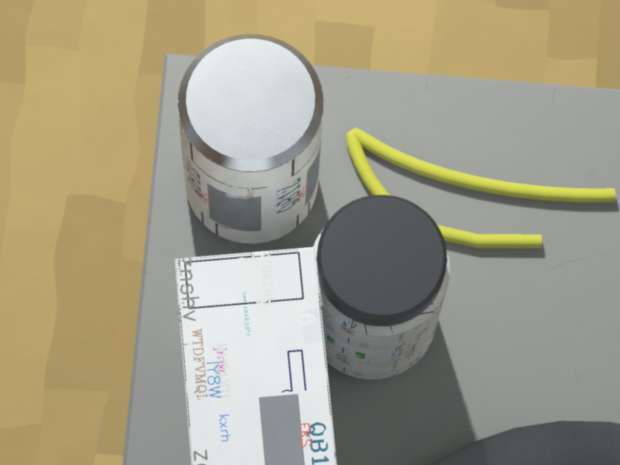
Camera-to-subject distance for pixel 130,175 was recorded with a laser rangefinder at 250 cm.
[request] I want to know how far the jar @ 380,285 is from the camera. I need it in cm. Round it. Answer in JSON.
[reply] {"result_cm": 129}
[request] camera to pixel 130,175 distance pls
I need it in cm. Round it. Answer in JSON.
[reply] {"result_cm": 250}
